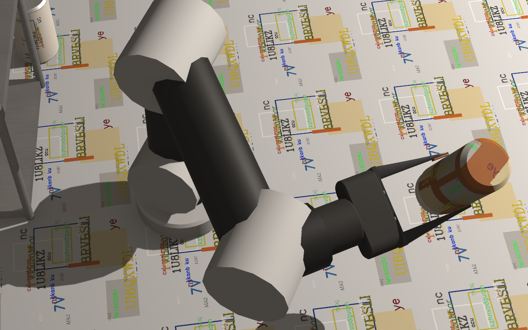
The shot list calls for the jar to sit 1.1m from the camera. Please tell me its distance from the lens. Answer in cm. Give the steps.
Real size ≈ 6.3 cm
Edges: (450, 154), (474, 201)
Apparent size = √((474 - 450)² + (201 - 154)²) = 53 px
Focal length ≈ 1160 px
Depth = focal length × real size / apparent size = 1160 × 6.3 / 53 = 137.9 cm
